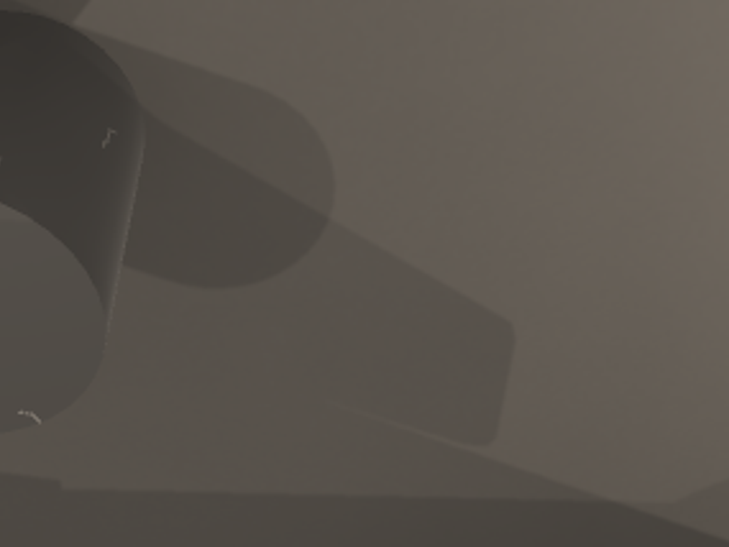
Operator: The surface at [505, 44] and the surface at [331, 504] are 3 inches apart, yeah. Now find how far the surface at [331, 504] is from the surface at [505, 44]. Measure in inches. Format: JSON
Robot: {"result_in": 3}
